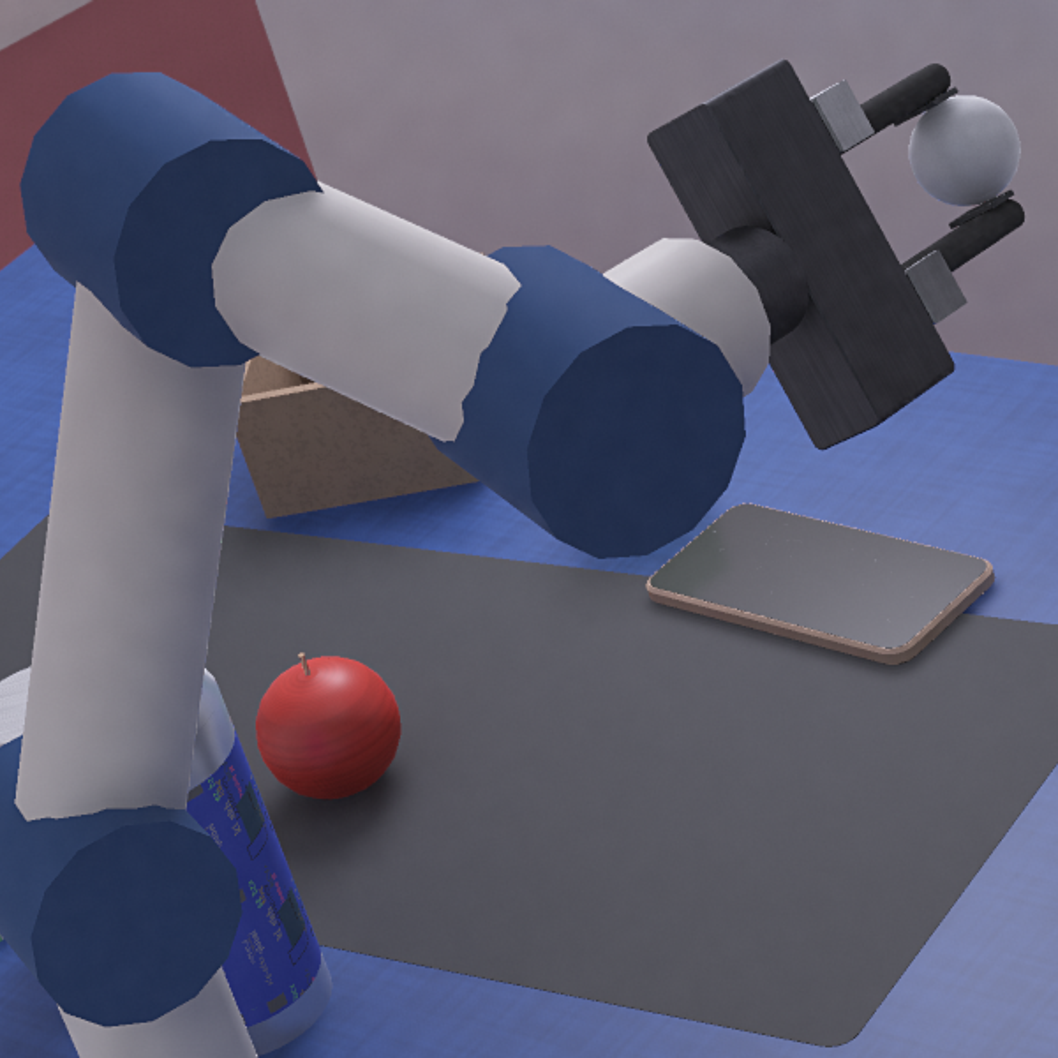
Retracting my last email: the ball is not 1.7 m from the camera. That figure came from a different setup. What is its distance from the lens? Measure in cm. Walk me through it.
Physical size ≈ 3.9 cm
Opposite edges: (925, 189), (1003, 111)
Size in the image = √((1003 - 925)² + (189 - 111)²) = 110 px
Focal length ≈ 3960 px
Distance = focal length × physical size / size in the image = 3960 × 3.9 / 110 = 140.4 cm
